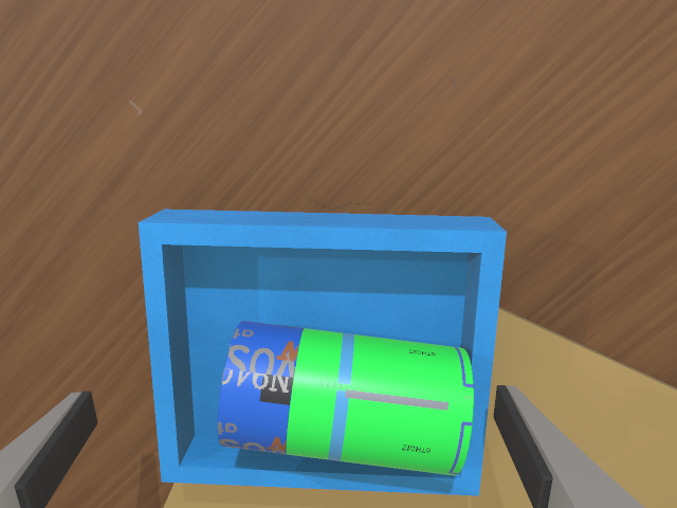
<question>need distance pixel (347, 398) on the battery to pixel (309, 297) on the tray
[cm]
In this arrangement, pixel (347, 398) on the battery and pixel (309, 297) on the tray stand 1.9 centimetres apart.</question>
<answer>The vector from pixel (347, 398) on the battery to pixel (309, 297) on the tray has a length of 1.9 centimetres.</answer>
